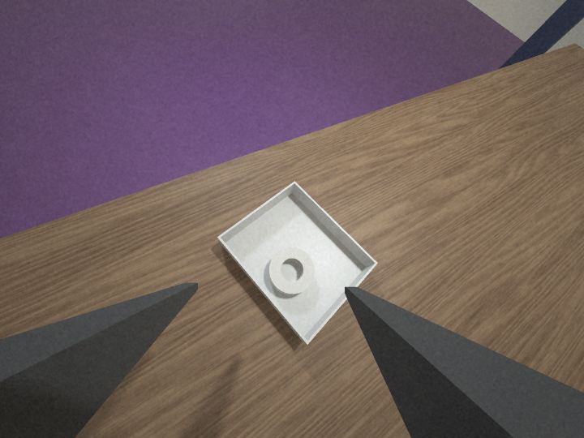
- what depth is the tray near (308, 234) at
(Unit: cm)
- Around 34cm.
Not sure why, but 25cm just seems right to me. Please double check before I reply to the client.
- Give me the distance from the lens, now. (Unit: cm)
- Around 34cm.
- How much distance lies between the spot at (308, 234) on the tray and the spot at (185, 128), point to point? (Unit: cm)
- Around 152cm.
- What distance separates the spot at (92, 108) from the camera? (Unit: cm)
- Around 143.4cm.
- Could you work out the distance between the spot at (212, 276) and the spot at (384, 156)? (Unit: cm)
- Around 39.3cm.
